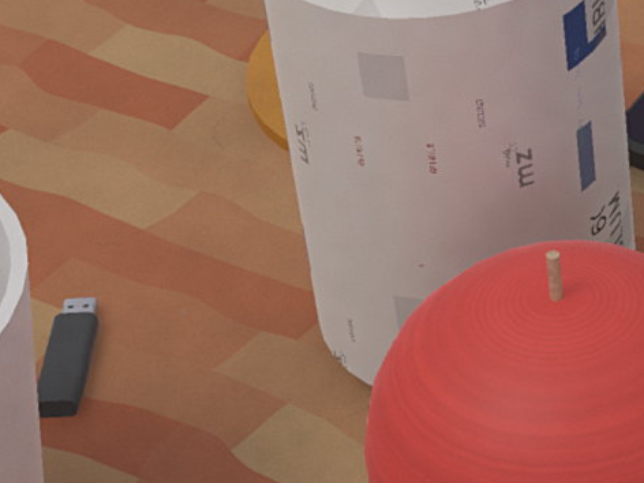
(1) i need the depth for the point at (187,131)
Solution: 66.7 centimeters
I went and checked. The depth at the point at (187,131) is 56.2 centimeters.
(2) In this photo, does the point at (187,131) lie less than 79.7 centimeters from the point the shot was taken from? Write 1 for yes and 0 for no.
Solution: 1
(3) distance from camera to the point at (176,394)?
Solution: 49.3 centimeters
